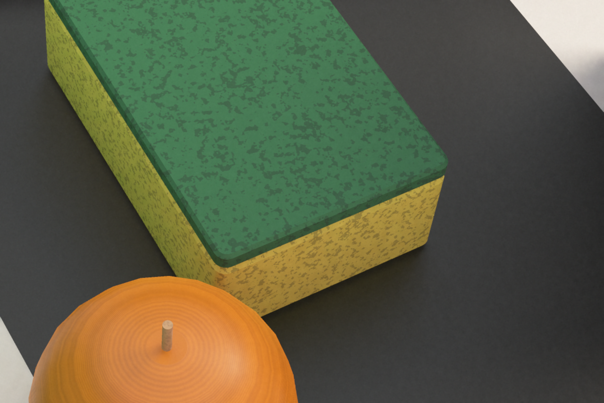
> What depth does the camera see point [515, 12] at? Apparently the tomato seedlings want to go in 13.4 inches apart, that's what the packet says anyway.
About 21.8 inches
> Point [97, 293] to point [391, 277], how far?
About 3.4 inches
